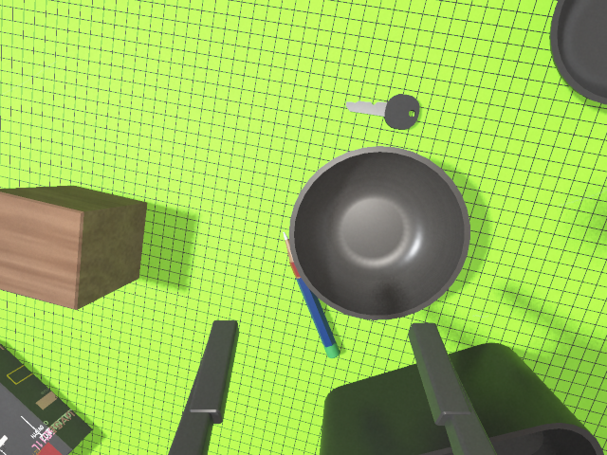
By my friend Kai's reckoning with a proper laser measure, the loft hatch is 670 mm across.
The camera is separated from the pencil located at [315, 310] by 213 mm.
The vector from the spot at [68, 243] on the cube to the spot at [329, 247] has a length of 148 mm.
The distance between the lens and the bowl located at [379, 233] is 204 mm.
